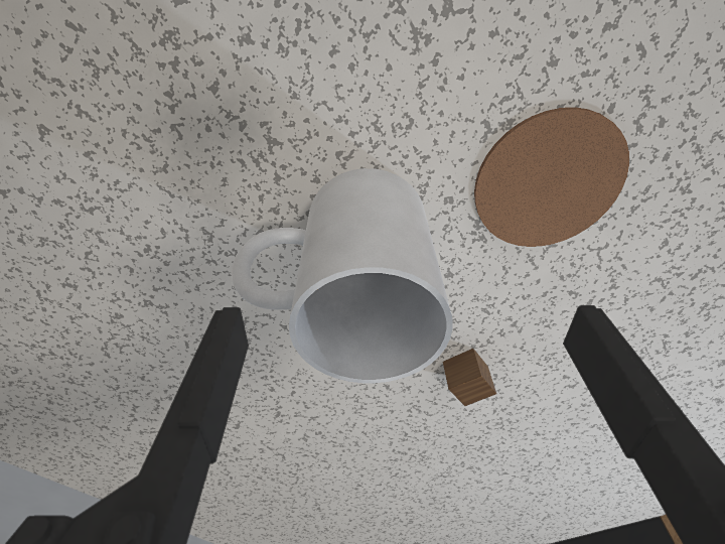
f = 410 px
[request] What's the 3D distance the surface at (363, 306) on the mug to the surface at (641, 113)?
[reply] roughly 200 mm
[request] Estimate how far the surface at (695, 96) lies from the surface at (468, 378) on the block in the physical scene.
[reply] roughly 239 mm
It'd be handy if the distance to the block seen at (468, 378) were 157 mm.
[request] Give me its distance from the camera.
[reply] roughly 343 mm
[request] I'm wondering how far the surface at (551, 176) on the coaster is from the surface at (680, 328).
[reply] roughly 205 mm
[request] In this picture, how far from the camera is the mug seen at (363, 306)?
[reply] roughly 270 mm
